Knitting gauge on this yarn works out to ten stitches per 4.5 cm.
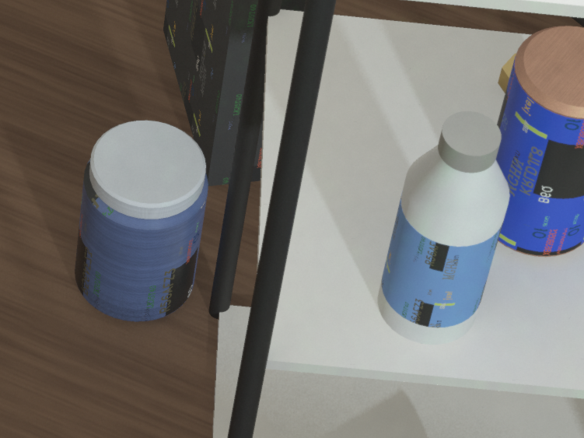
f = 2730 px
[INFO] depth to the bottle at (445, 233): 139 cm
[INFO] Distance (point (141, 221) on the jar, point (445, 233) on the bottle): 38 cm
